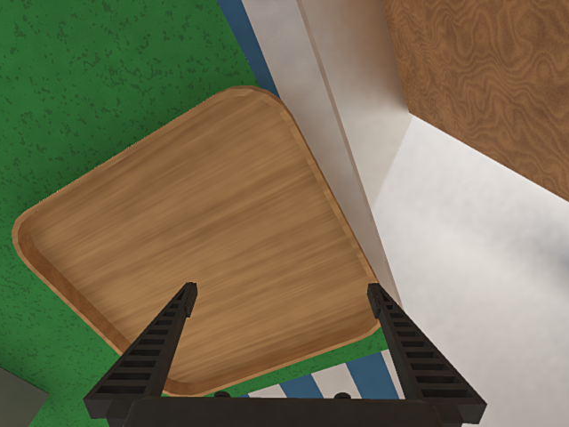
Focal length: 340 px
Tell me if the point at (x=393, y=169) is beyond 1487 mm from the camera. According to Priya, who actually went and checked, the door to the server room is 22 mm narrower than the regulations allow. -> No
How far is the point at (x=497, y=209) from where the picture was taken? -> The depth is 1042 mm.
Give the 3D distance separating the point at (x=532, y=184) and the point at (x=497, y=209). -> ~110 mm
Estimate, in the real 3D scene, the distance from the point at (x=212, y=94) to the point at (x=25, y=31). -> Just about 78 mm.
